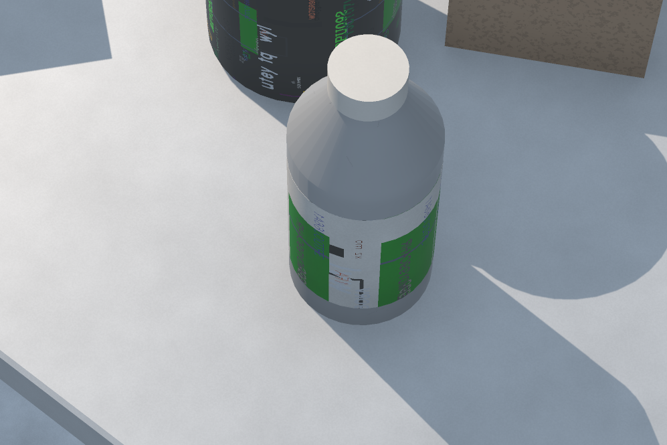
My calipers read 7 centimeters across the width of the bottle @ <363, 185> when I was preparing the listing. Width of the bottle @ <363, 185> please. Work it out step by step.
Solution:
Real size ~ 7.0 cm (as stated)
Answer: 7.0 cm
